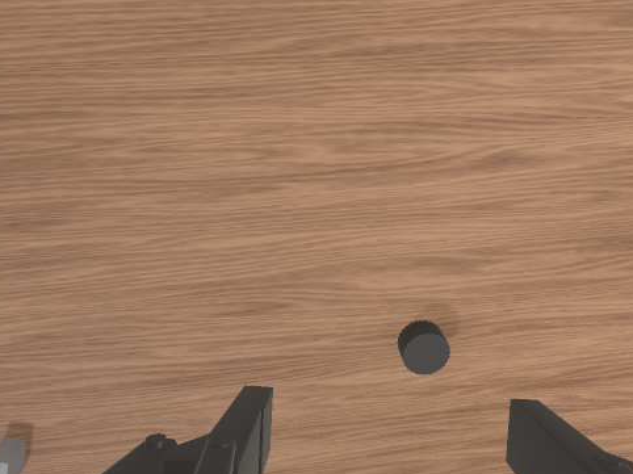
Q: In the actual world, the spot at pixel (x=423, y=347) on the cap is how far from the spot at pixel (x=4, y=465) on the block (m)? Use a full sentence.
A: A straight line from the spot at pixel (x=423, y=347) on the cap to the spot at pixel (x=4, y=465) on the block would be 0.382 m long.
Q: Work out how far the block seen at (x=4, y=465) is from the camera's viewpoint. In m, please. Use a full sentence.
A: Seen from the camera, the block seen at (x=4, y=465) lies at a depth of 0.405 m.
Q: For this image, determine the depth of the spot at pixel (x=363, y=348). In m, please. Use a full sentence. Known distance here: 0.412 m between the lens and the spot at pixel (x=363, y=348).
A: The spot at pixel (x=363, y=348) sits 0.412 m from the camera.
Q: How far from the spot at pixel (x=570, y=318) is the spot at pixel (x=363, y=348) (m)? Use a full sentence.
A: The segment joining the spot at pixel (x=363, y=348) and the spot at pixel (x=570, y=318) has a length of 0.2 m.
